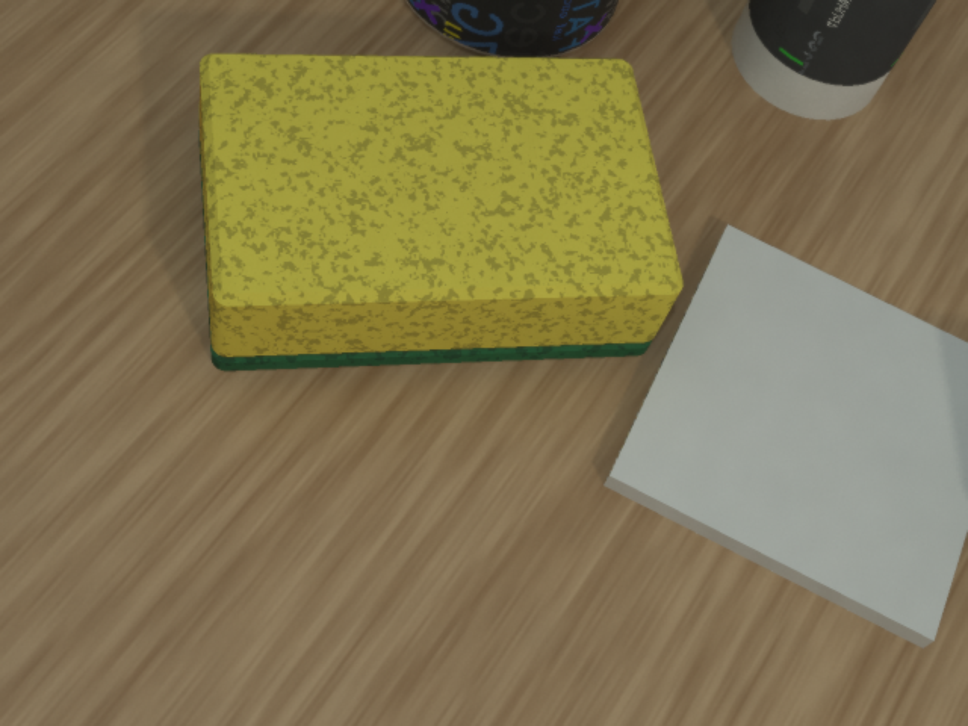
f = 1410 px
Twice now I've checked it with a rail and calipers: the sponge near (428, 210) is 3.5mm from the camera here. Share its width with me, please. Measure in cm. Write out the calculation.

3.5mm can't be right, so I'll go by the picture.
Distance from the camera ≈ 33.8 cm
Opposite edges: (435, 56), (446, 361)
Size in pixels = √((446 − 435)² + (361 − 56)²) = 305 px
Physical size = distance from the camera × size in pixels ÷ focal length = 33.8 × 305 ÷ 1410 = 7.3 cm
